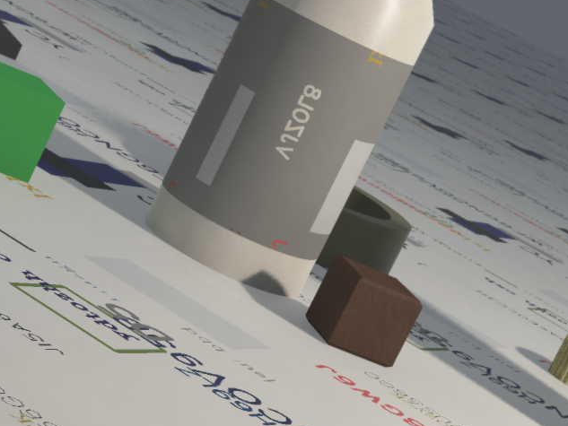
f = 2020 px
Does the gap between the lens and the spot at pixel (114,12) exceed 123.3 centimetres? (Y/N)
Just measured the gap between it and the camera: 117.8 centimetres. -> N.
